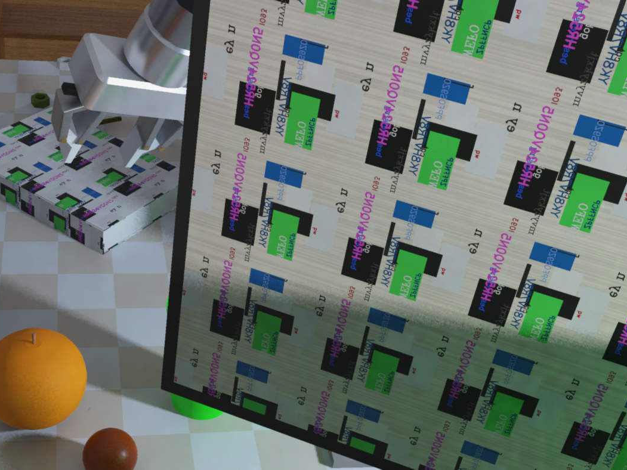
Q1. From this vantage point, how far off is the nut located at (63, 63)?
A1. Its depth is about 1209 mm.

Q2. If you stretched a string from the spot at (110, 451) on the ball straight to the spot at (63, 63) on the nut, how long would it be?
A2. Roughly 676 mm.

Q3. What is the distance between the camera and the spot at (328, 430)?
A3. 601 mm or so.

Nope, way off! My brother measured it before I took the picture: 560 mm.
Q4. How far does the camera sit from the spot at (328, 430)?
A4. The camera is 560 mm from the spot at (328, 430).

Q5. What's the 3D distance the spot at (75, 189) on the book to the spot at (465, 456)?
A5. Straight line: 492 mm.

